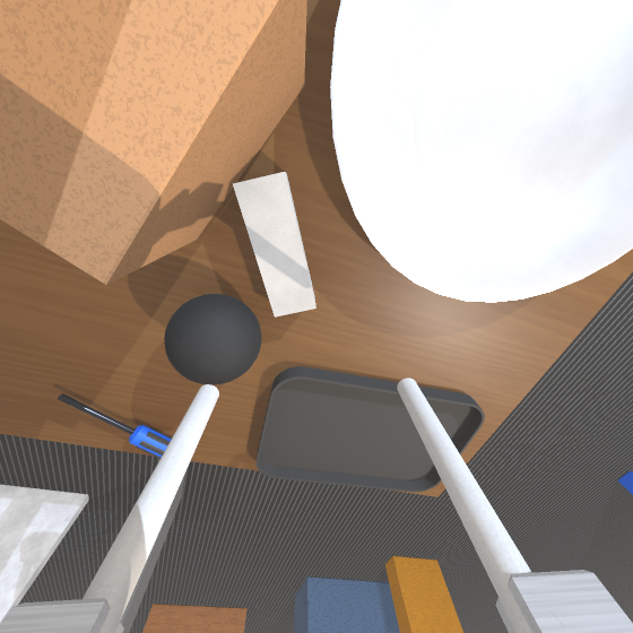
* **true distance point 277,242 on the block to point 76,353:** 19.7 centimeters
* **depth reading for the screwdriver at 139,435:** 23.9 centimeters
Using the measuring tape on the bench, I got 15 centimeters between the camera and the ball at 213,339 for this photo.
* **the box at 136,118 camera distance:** 7.4 centimeters
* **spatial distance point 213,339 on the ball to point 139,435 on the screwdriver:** 16.6 centimeters
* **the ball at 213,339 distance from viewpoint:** 15 centimeters
